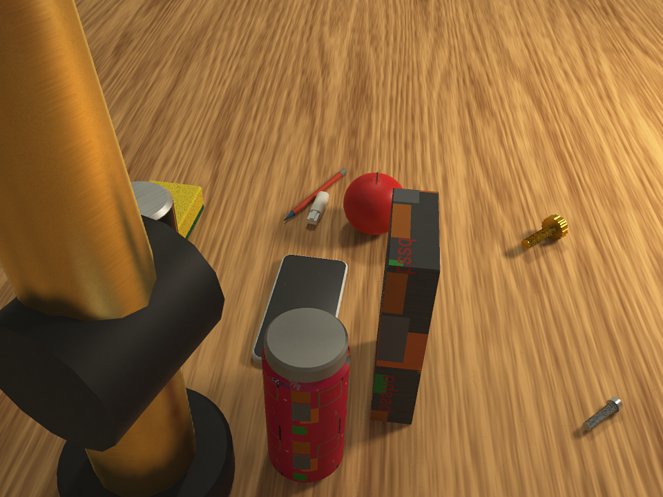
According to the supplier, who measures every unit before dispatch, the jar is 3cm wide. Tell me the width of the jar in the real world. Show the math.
Actual span = 3.0 cm (as stated)
There's nothing to calculate: the width is 3.0 cm.
